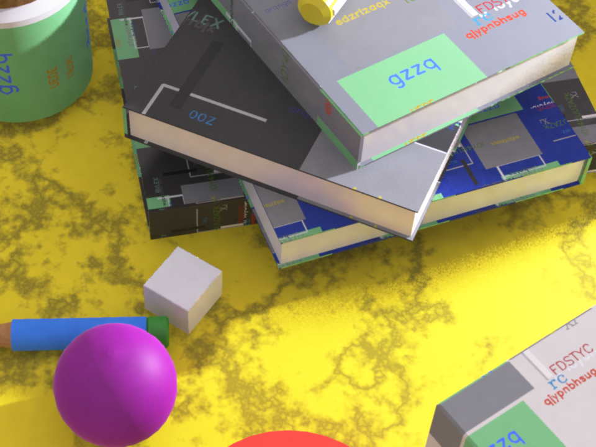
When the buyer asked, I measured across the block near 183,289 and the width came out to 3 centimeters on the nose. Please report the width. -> Based on your figure, 3 centimeters.
